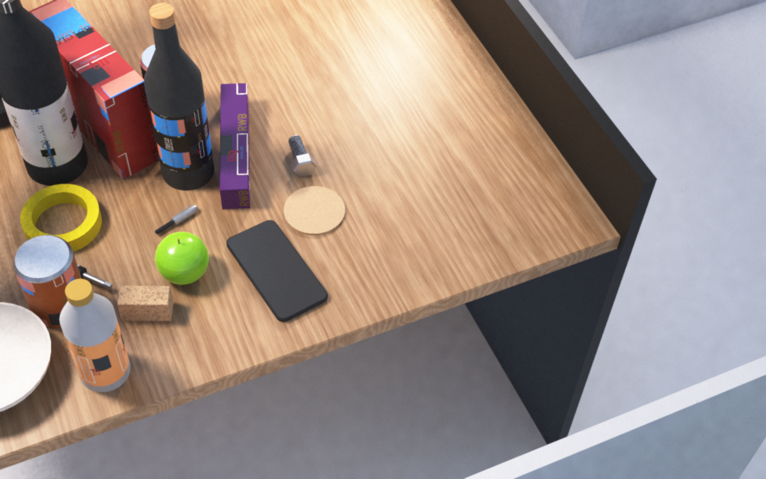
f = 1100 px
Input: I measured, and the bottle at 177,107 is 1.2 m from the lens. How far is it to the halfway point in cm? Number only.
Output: 60
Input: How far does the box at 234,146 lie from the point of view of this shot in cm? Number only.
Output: 131
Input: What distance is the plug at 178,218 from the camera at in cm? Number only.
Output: 127
